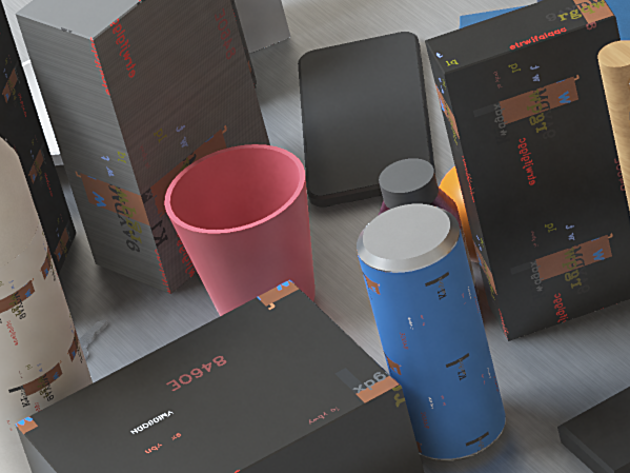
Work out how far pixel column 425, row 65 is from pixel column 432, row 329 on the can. 0.38 m.
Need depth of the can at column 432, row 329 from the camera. 1.79 m.
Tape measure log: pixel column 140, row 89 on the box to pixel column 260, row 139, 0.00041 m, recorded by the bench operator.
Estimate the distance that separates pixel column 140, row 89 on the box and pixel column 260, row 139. It looks closer to 0.11 m, so I'd double-check that 0.00041 m.
